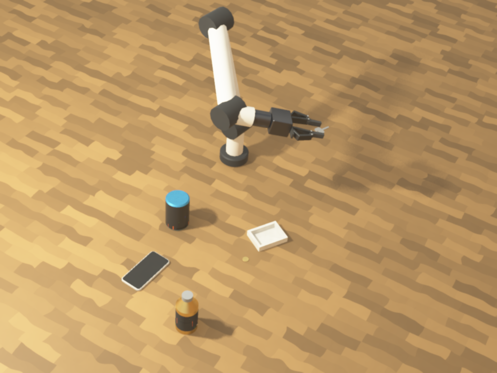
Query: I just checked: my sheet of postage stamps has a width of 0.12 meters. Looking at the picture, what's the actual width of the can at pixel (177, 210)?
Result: 0.07 meters.
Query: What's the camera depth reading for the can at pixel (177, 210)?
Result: 2.4 meters.
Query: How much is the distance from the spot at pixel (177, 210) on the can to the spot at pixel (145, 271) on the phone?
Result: 0.21 meters.
